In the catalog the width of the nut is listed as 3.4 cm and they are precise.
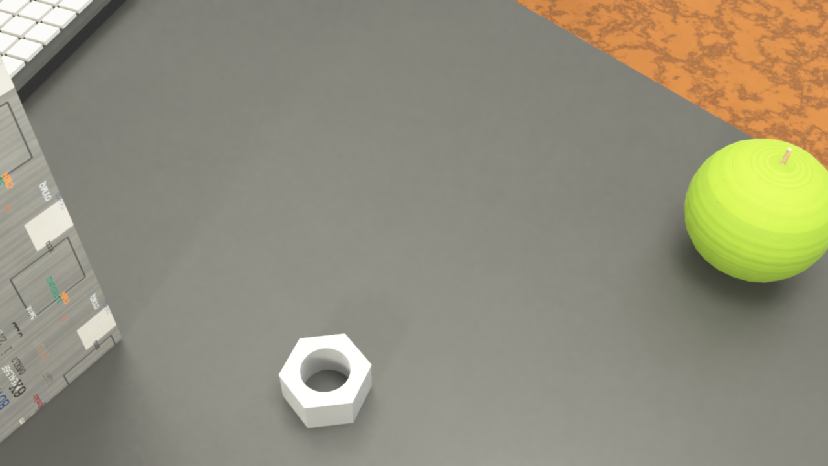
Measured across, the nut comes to 3.4 cm.
